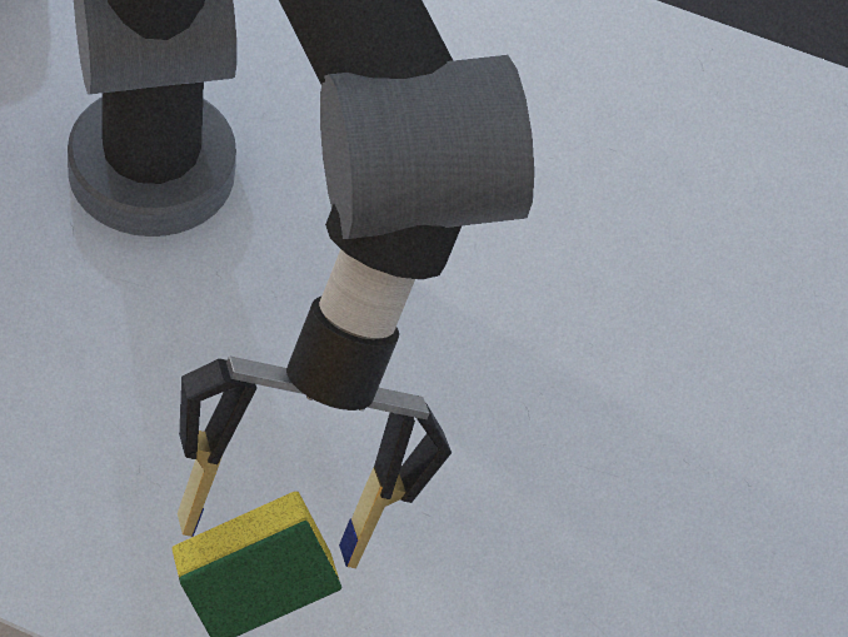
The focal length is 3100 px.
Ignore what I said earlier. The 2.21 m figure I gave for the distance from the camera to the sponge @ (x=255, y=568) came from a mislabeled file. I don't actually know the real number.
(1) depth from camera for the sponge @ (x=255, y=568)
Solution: Estimated at 1.97 m.
